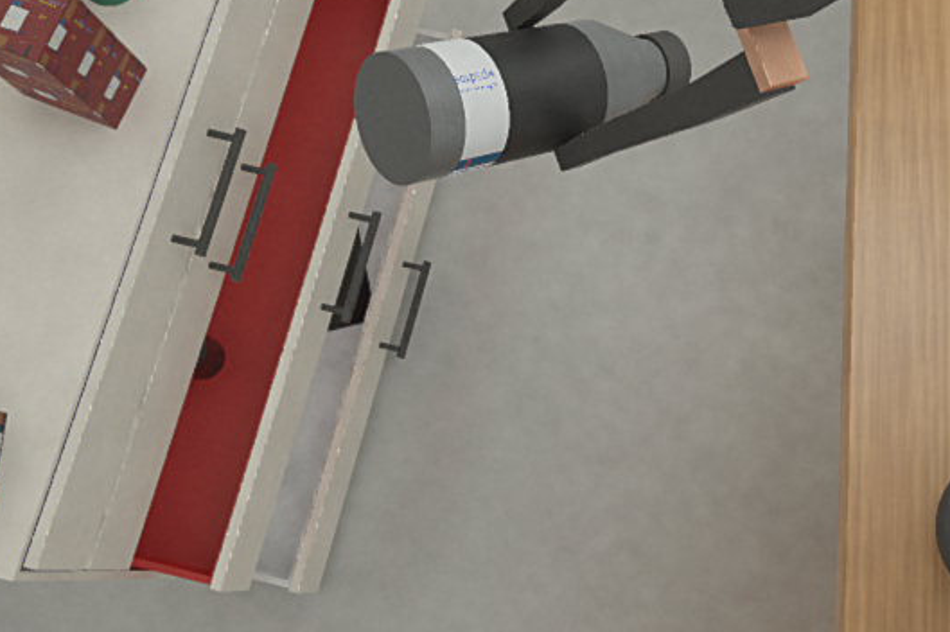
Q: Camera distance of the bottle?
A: Approximately 49.6 centimetres.
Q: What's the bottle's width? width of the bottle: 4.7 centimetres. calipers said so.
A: 4.7 centimetres.
